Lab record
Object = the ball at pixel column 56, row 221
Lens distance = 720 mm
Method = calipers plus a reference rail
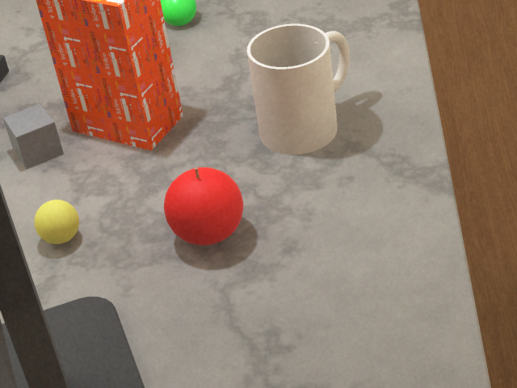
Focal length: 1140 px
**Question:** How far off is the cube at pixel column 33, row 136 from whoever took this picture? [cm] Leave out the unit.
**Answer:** 79.4

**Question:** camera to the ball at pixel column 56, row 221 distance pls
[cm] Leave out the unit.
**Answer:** 72

